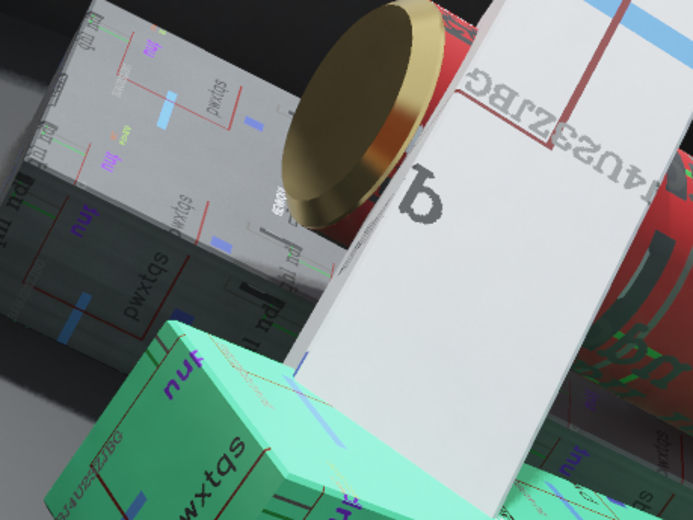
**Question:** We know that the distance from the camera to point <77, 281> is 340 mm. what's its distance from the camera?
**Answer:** 340 mm.

